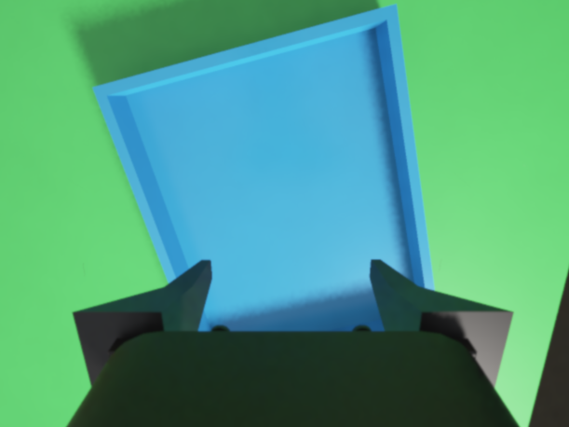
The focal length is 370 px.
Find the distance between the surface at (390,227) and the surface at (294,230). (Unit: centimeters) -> Approx. 7 cm.
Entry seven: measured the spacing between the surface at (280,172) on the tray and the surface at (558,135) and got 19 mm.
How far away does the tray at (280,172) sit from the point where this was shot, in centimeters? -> Approx. 26 cm.
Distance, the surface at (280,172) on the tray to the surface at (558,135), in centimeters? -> That 19 mm doesn't fit this picture. I'd estimate 19 cm.
